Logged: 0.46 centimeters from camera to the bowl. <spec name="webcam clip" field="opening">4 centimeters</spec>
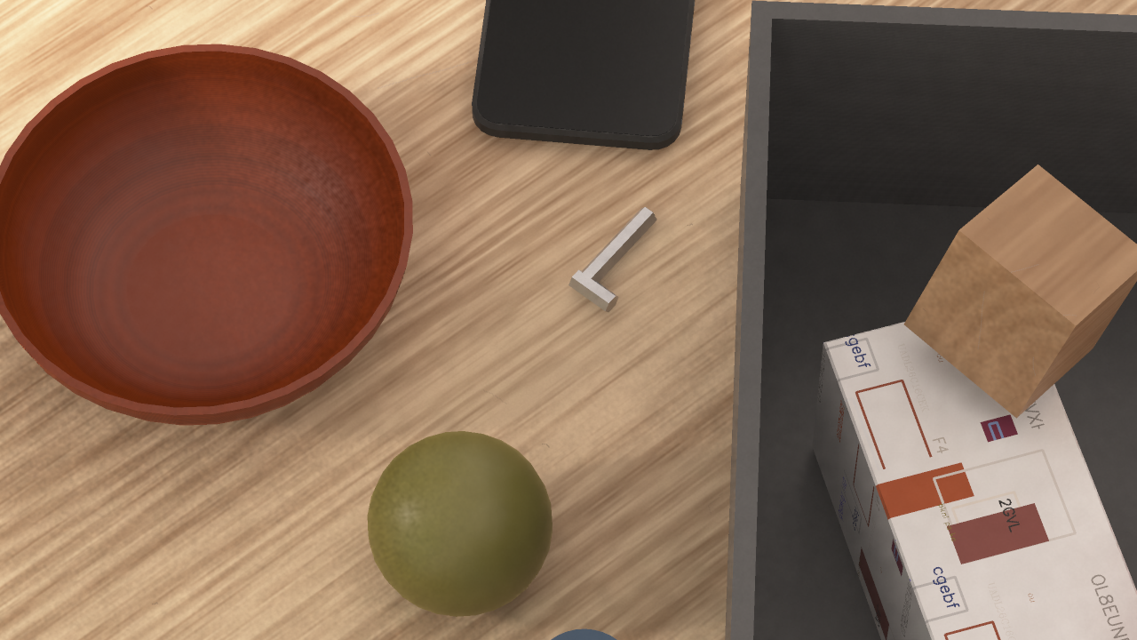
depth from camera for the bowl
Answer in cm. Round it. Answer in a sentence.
0.46 centimeters can't be right. It looks like about 131 centimeters.
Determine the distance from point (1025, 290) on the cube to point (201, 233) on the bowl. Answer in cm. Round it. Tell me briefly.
Estimated: 33 centimeters.
